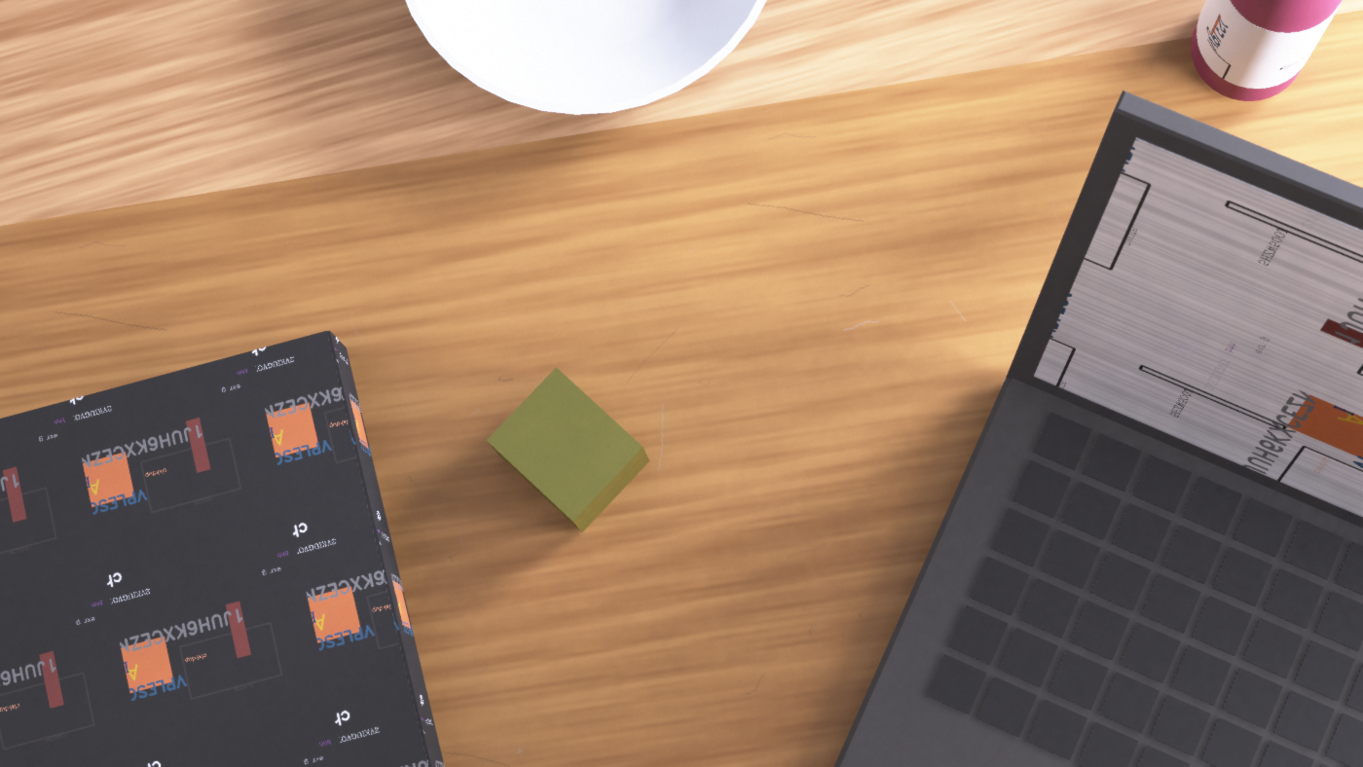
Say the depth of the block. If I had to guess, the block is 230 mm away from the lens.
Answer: 813 mm
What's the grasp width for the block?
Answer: 48 mm
